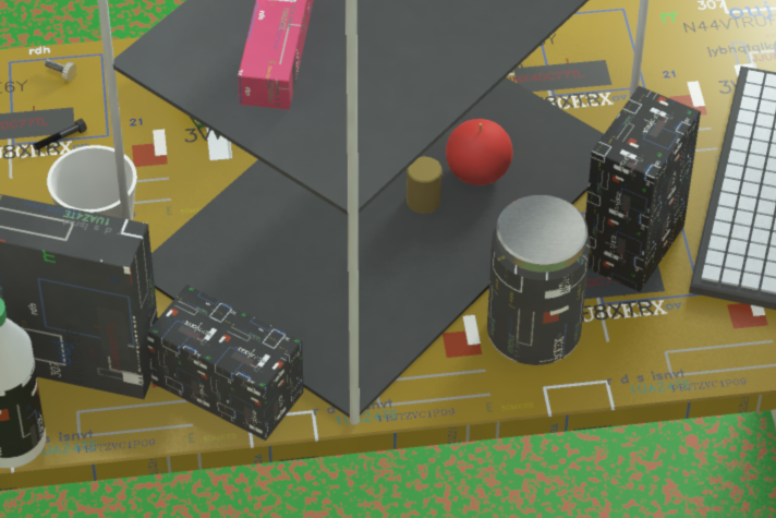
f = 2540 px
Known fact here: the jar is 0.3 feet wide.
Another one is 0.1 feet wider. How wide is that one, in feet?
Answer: 0.4 feet
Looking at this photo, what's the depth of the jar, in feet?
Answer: 7.7 feet
